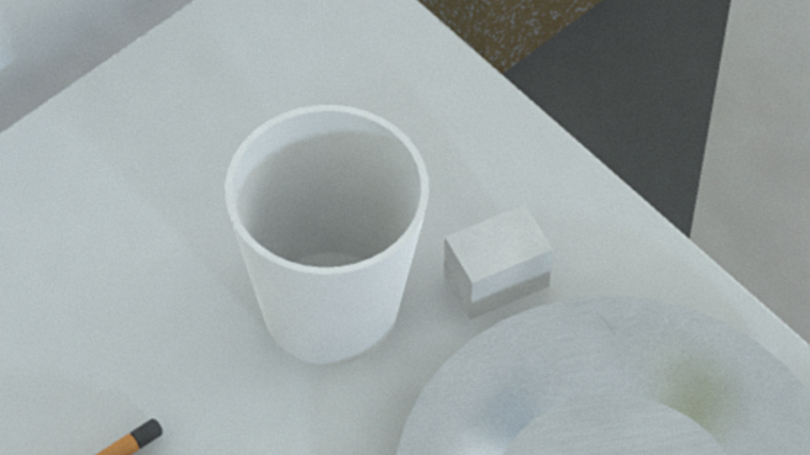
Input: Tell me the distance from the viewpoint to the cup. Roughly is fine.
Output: About 118 centimeters.
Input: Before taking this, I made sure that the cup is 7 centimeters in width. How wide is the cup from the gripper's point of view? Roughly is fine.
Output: It's 7 centimeters.
